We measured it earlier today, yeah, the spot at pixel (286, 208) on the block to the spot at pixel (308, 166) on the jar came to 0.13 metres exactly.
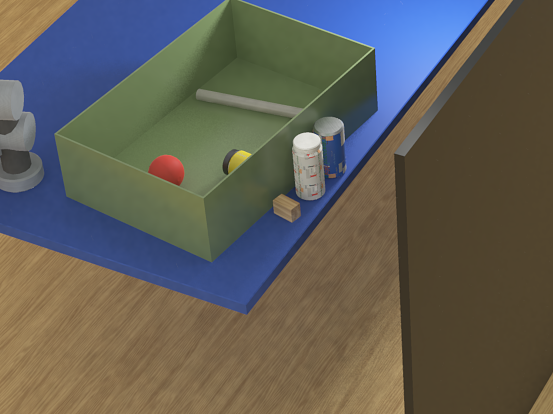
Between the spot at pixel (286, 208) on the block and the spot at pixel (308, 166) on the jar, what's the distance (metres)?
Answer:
0.13 metres
